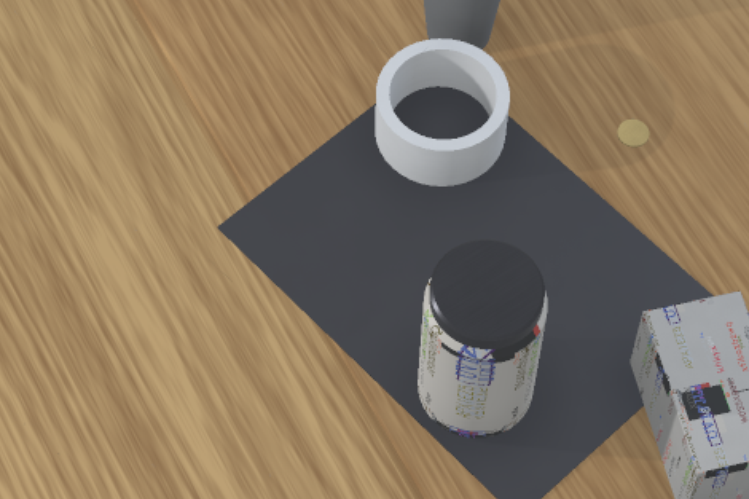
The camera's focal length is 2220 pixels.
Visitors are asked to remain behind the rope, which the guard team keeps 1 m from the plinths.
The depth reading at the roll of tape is 1.6 m.
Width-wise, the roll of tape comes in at 0.1 m.
